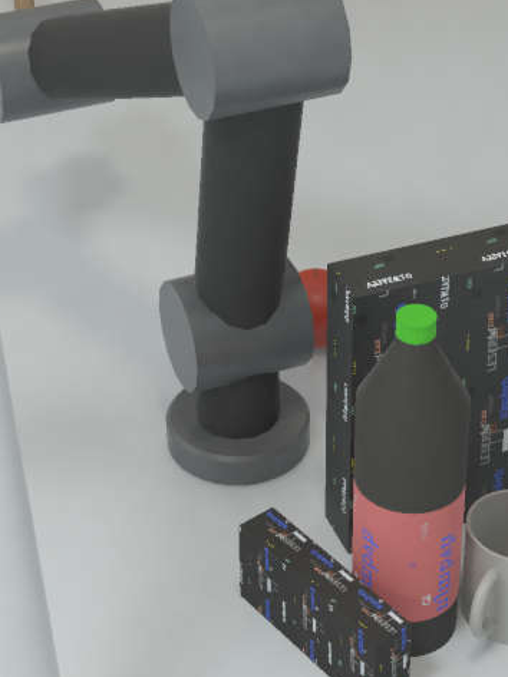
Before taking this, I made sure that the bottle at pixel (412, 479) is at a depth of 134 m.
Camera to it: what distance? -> It looks closer to 134 centimetres, so I'd double-check that 134 m.
